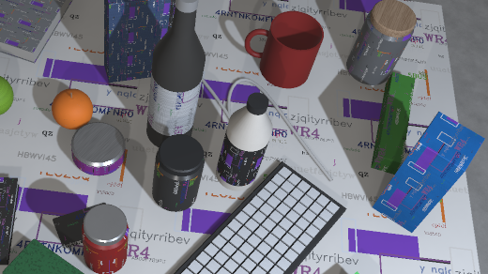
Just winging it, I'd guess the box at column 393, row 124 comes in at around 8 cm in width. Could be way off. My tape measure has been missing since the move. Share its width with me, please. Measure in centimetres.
about 4.7 centimetres
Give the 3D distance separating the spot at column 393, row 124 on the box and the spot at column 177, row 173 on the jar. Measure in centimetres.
about 41.7 centimetres
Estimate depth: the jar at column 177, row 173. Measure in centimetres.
about 95.7 centimetres
